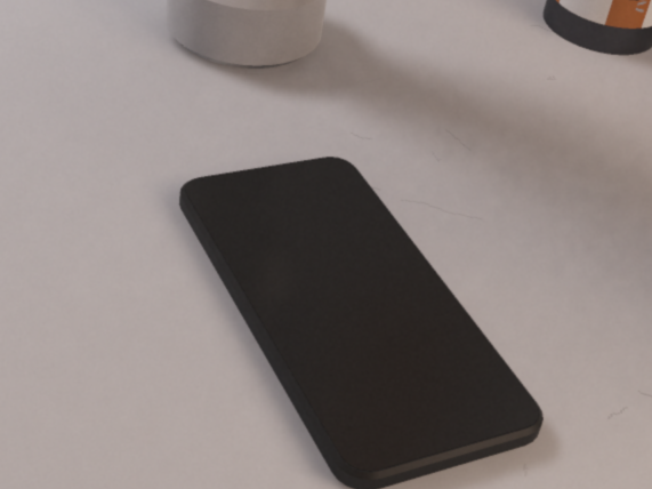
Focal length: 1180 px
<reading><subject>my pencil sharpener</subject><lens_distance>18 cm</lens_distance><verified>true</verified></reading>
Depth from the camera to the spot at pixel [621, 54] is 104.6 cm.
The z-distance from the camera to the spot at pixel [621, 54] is 104.6 cm.
